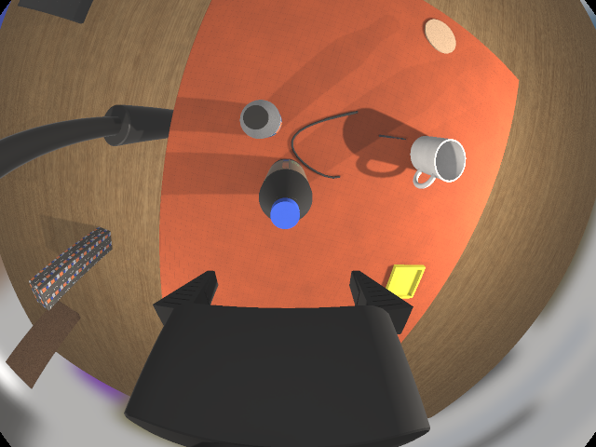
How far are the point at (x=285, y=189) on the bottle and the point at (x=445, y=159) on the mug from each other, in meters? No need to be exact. I get 0.36 m.
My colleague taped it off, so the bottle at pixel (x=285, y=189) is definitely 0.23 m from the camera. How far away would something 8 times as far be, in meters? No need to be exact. That comes to 1.84 m.
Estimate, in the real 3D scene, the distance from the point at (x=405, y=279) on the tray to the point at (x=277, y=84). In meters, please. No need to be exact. 0.49 m
